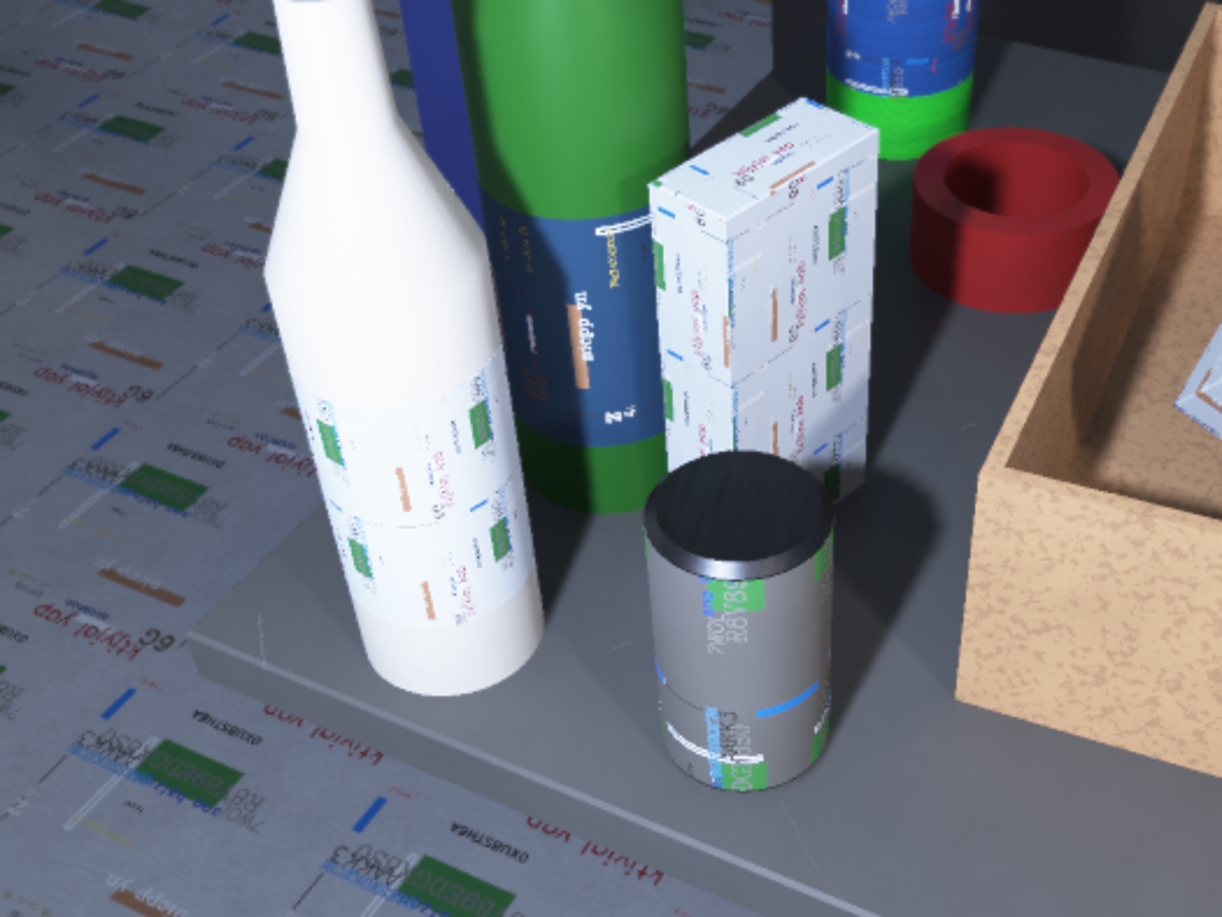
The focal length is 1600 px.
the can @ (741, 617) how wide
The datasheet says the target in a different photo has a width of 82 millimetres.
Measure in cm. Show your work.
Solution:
Depth ≈ 56.8 cm
Edge pixels: (652, 620), (829, 620)
Apparent size = 829 - 652 = 177 px
Physical size = depth · apparent size / focal length = 56.8 · 177 / 1600 = 6.3 cm
